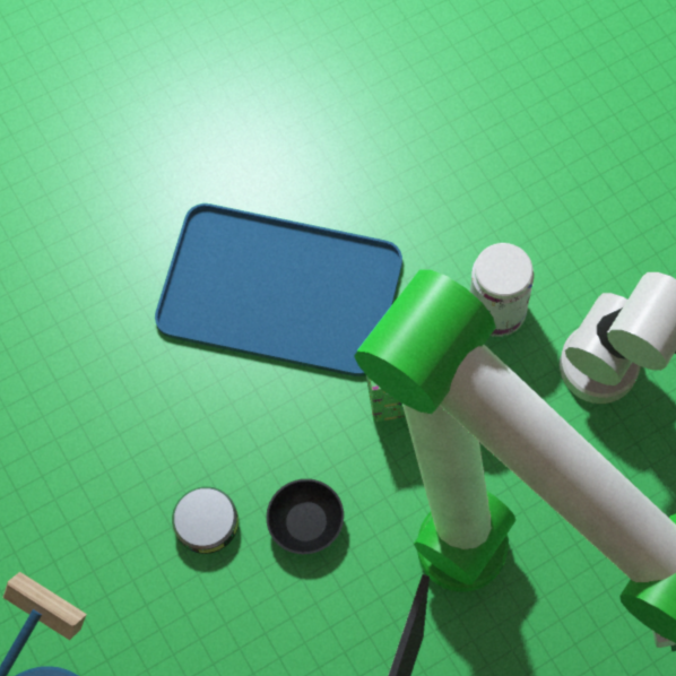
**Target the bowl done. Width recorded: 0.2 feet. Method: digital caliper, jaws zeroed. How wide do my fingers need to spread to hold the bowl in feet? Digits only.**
0.2

